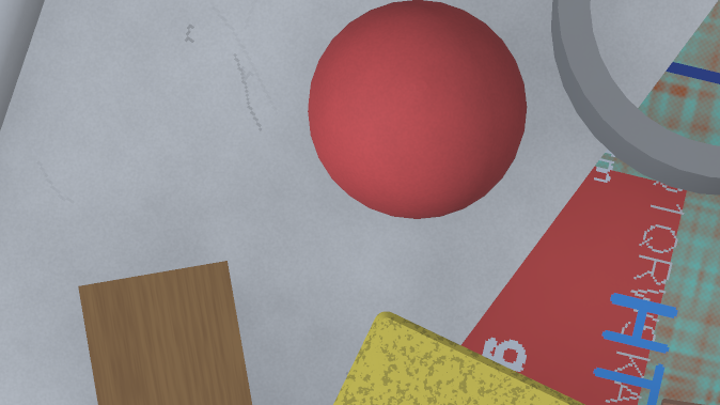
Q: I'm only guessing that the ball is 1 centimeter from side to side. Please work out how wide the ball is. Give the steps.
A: Depth ≈ 92.1 cm
Edges: (309, 97), (524, 121)
Span in pixels = √((524 - 309)² + (121 - 97)²) = 216 px
Focal length ≈ 3600 px
Physical span = depth · span in pixels / focal length = 92.1 · 216 / 3600 = 5.5 cm
